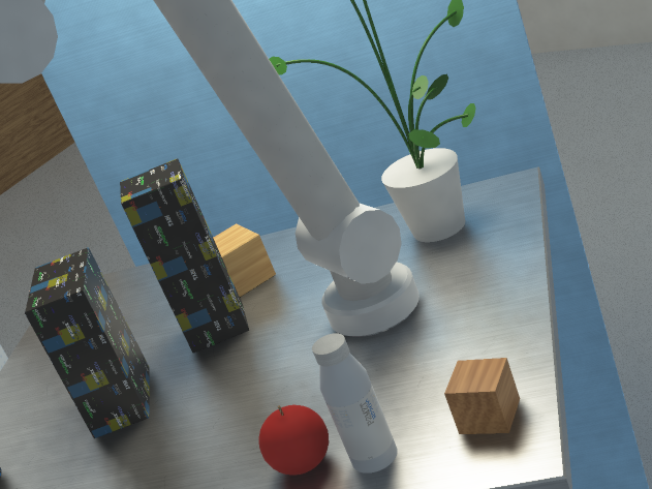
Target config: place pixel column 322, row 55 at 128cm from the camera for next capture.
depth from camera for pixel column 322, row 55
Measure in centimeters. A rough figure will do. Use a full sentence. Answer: Relative to the camera, pixel column 322, row 55 sits at a depth of 164cm.
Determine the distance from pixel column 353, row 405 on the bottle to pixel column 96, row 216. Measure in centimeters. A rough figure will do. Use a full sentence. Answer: Between pixel column 353, row 405 on the bottle and pixel column 96, row 216, the distance is 340cm.
